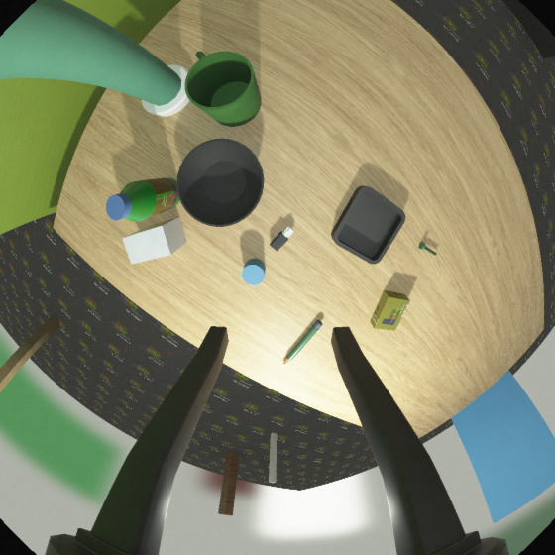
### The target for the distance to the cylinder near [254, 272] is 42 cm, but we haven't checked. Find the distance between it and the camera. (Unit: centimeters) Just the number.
35.5

